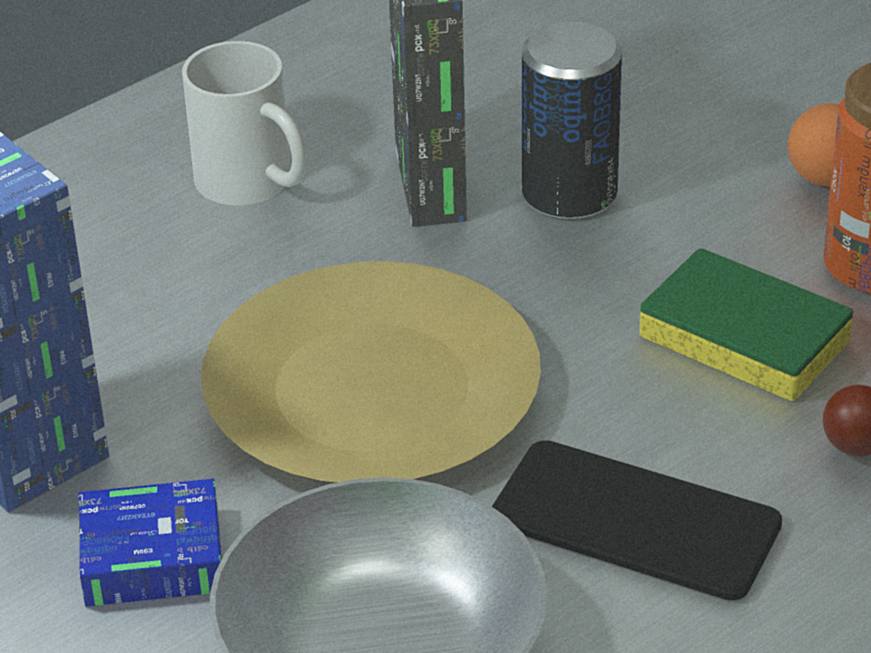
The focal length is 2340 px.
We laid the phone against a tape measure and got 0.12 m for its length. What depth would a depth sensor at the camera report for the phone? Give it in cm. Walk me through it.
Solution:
True size ≈ 12.0 cm (given)
Edges: (508, 481), (765, 558)
Apparent size = √((765 - 508)² + (558 - 481)²) = 268 px
Distance from the camera = focal length · true size / apparent size = 2340 · 12.0 / 268 = 104.8 cm
